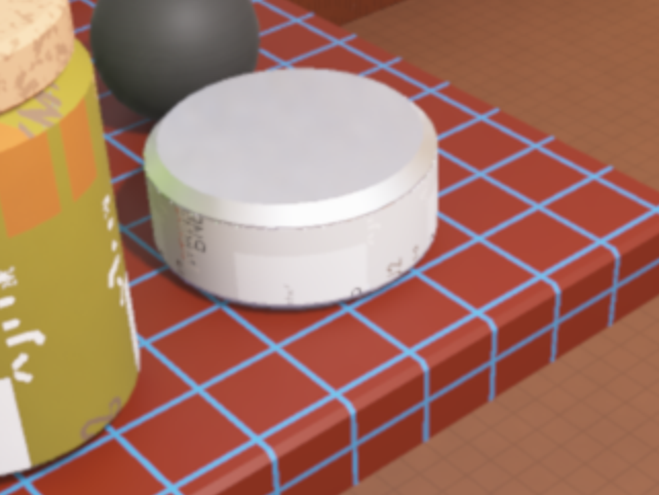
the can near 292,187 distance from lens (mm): 367
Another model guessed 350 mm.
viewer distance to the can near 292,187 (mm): 367
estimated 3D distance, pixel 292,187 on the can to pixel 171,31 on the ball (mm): 90
